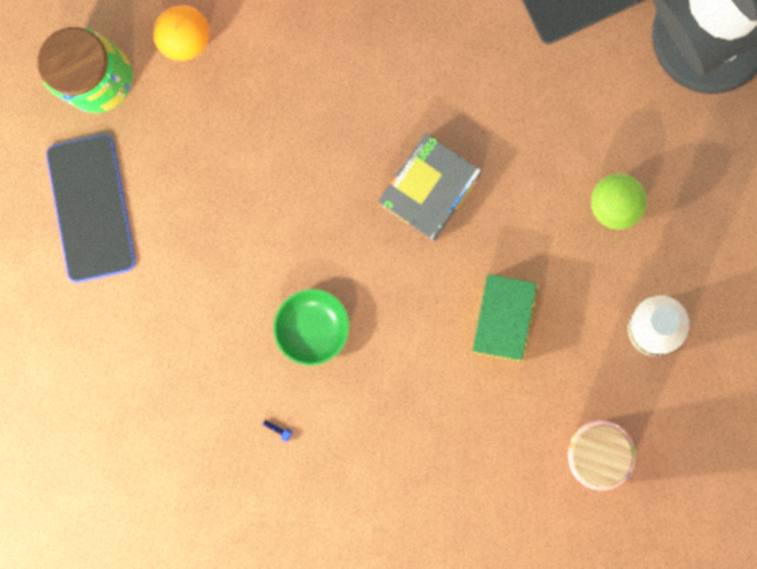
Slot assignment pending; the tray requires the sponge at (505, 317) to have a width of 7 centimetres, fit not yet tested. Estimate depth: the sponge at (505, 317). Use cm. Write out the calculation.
Actual size ≈ 5.7 cm
Endpoints: (479, 312), (529, 322)
Size in pixels = √((529 - 479)² + (322 - 312)²) = 51 px
Focal length ≈ 1840 px
Distance = focal length × actual size / size in pixels = 1840 × 5.7 / 51 = 205.6 cm
